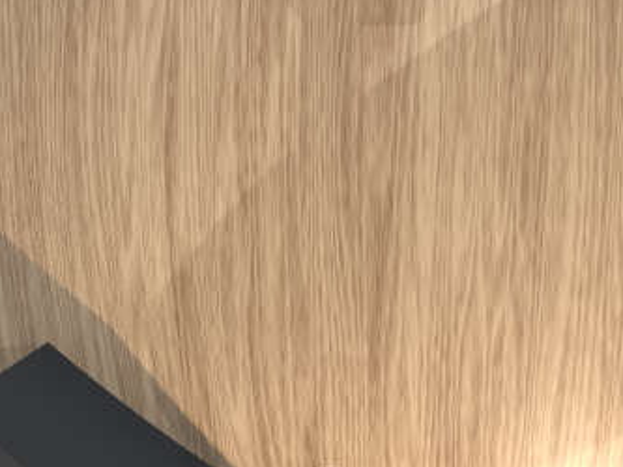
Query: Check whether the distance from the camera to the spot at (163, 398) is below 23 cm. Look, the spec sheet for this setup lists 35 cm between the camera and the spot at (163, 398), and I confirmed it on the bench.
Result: no
